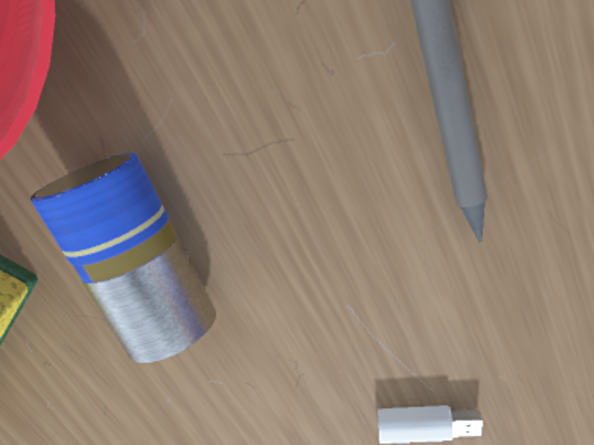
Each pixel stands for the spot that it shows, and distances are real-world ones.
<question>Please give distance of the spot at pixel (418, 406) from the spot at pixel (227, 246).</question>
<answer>104 millimeters</answer>
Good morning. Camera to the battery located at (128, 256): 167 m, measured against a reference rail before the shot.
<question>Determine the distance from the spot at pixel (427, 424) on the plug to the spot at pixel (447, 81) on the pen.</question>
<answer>133 millimeters</answer>
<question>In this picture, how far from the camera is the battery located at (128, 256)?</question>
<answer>It looks closer to 167 millimeters, so I'd double-check that 167 m.</answer>
